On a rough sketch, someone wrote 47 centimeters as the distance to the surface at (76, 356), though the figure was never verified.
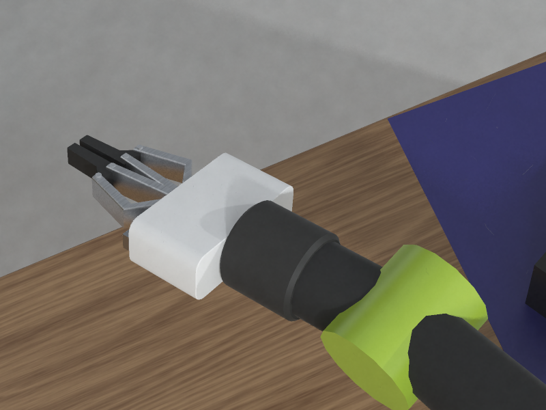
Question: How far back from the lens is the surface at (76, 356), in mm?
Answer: 992

